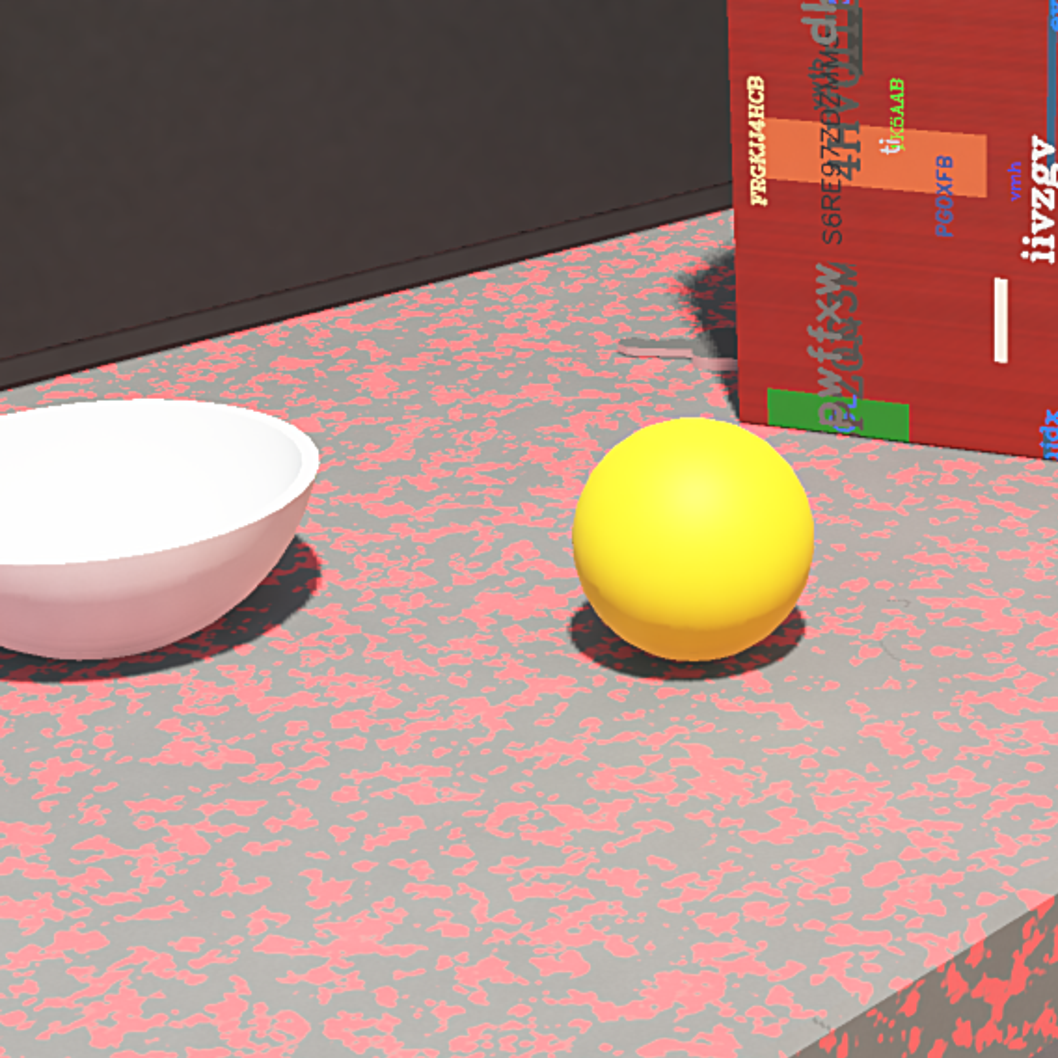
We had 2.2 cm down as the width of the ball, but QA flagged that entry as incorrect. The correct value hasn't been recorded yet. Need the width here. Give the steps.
Depth ≈ 52.8 cm
Edges: (607, 454), (777, 623)
Size in pixels = sqrt((777 - 607)^2 + (623 - 454)^2) = 240 px
Focal length ≈ 3050 px
True size = depth * size in pixels / focal length = 52.8 * 240 / 3050 = 4.2 cm
